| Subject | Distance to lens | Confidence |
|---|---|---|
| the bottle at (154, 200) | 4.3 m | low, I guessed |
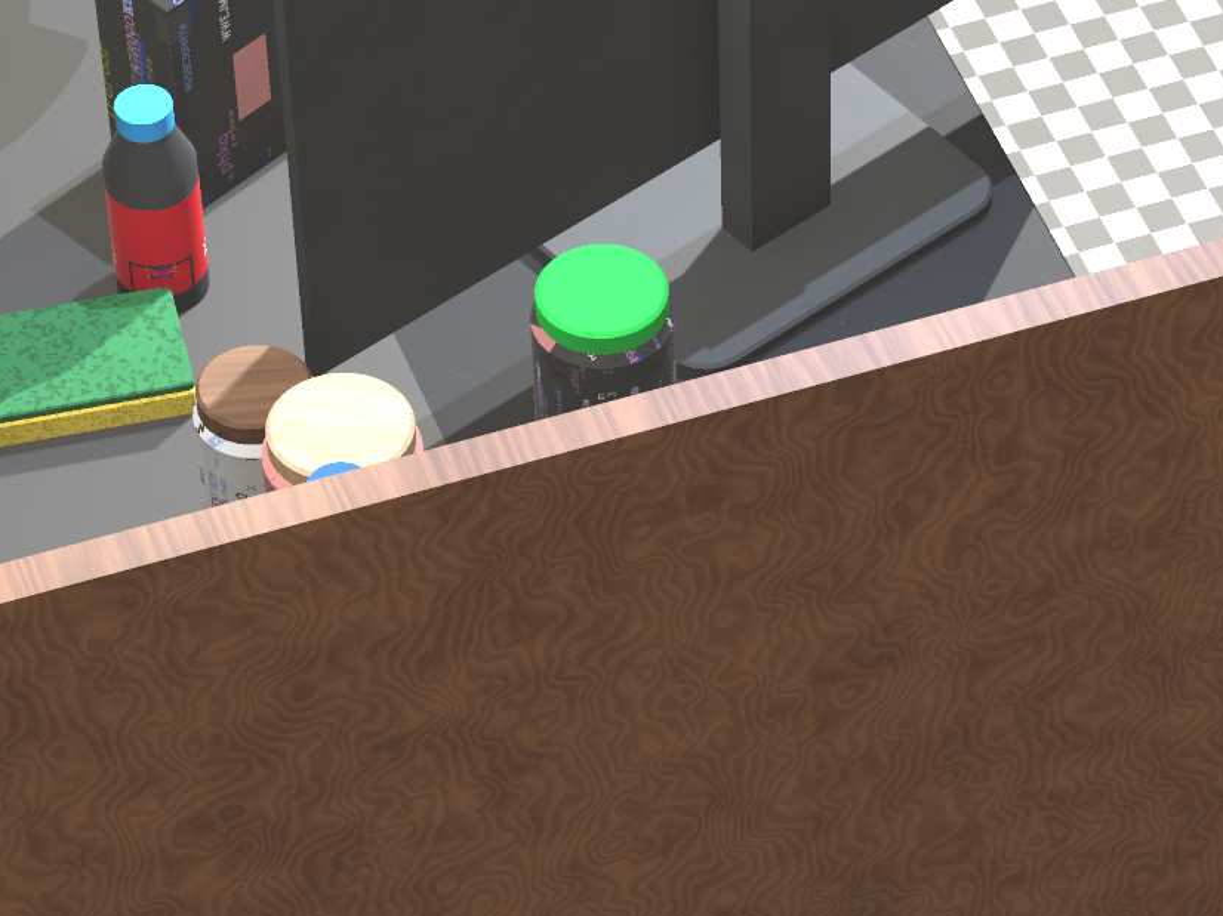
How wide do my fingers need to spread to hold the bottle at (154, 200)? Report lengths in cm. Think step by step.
Distance ≈ 318.2 cm
Opposite edges: (106, 204), (201, 194)
Apparent size = sqrt((201 - 106)^2 + (204 - 194)^2) = 96 px
Focal length ≈ 6130 px
Real size = distance * apparent size / focal length = 318.2 * 96 / 6130 = 5.0 cm
